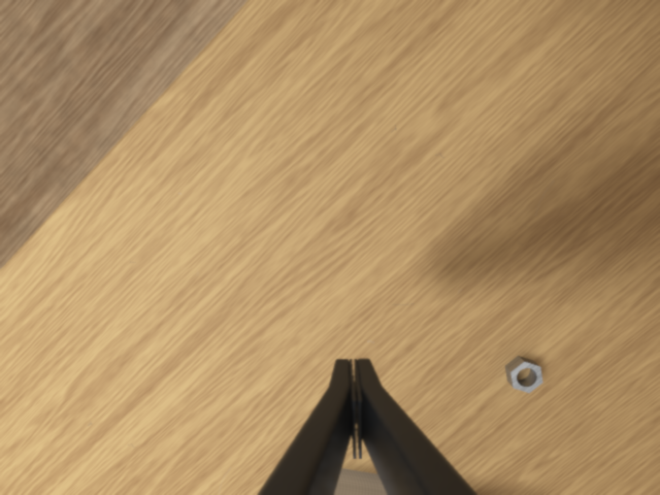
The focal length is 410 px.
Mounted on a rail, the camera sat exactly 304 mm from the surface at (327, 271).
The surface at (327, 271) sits 304 mm from the camera.
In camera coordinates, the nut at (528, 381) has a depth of 306 mm.
